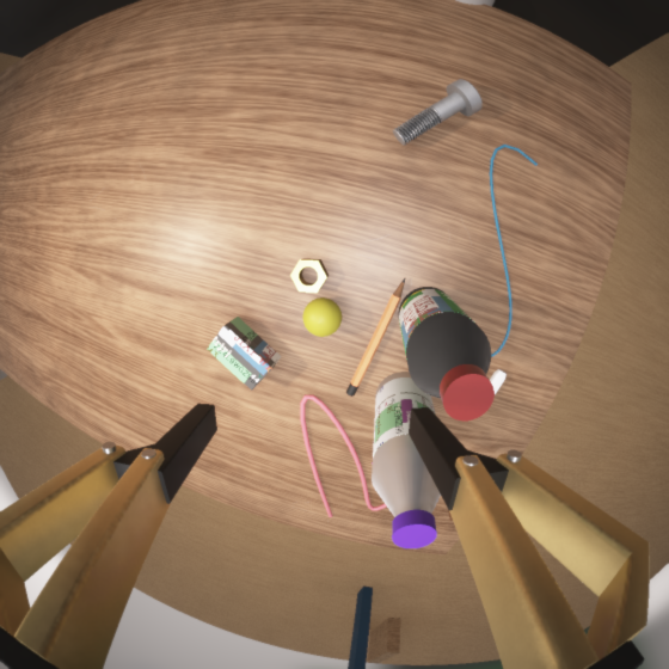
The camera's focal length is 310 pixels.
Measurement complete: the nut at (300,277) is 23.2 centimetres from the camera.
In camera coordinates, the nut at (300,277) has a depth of 23.2 centimetres.
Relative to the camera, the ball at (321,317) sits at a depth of 21.8 centimetres.
